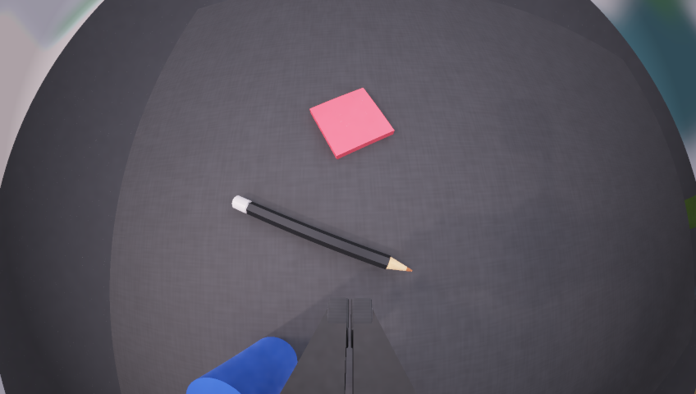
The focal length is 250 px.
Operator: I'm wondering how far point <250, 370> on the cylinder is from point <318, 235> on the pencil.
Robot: around 97 millimetres
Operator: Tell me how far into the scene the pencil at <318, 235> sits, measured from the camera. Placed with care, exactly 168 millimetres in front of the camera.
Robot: 168 millimetres
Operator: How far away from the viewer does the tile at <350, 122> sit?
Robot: around 200 millimetres
